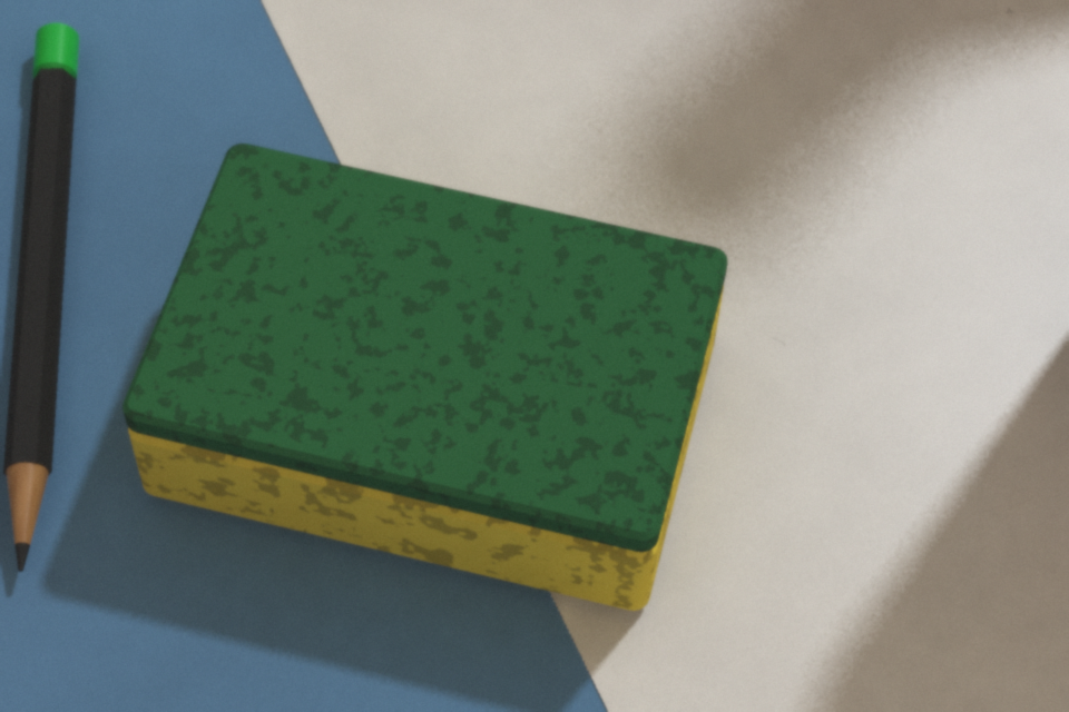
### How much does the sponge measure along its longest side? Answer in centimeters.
8.9 cm

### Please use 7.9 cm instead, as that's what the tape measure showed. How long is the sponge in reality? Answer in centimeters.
7.9 cm

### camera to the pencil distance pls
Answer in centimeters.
35.3 cm

